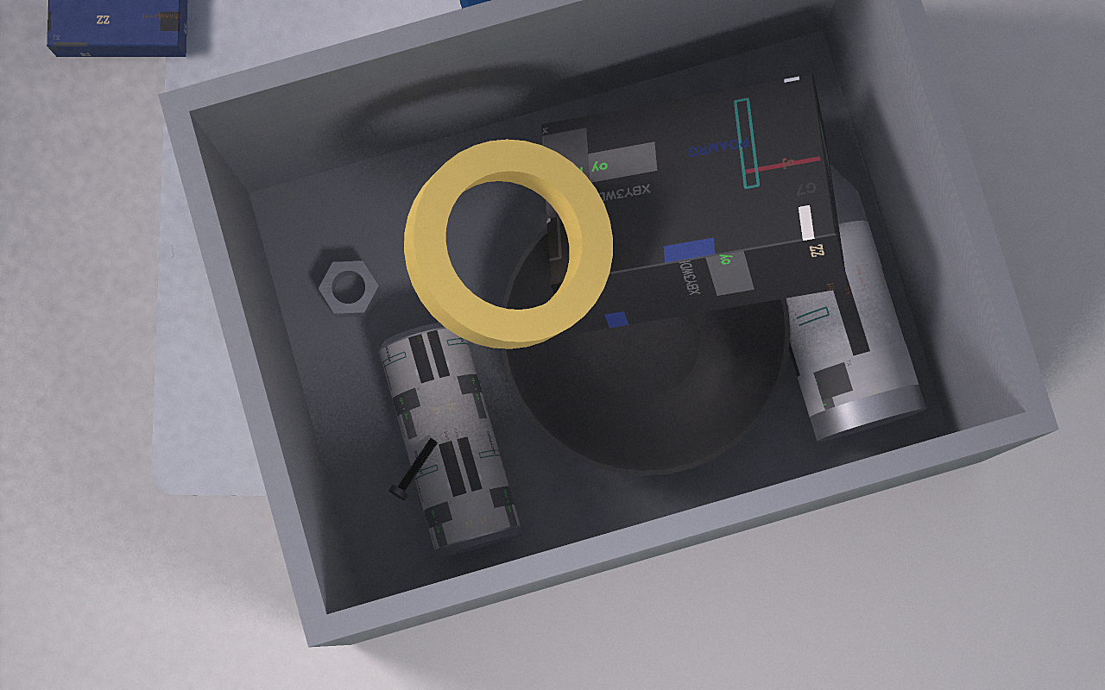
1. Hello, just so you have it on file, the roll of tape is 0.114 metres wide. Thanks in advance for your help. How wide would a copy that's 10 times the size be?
That would be 1.14 metres.
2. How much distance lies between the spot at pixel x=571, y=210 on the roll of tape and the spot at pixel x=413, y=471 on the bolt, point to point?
Straight line: 0.196 metres.
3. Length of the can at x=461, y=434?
It's 0.135 metres long.
